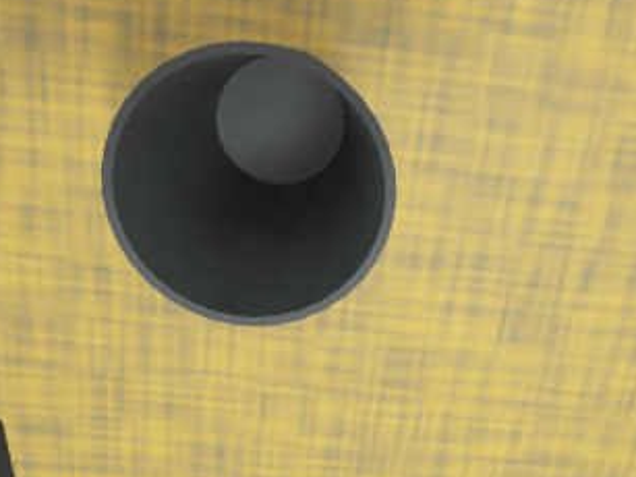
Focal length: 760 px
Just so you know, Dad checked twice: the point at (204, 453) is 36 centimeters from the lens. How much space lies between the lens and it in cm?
36

